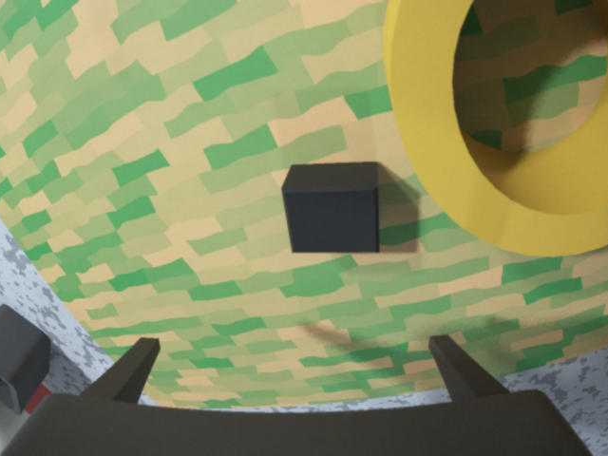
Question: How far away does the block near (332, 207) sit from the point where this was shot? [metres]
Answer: 0.139 m.

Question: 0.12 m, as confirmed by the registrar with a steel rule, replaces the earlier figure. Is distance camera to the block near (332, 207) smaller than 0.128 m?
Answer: Yes.

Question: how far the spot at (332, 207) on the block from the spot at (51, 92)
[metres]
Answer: 0.124 m.

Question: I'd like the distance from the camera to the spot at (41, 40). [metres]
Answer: 0.12 m.

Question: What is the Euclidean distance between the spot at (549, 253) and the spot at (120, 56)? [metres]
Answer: 0.152 m.

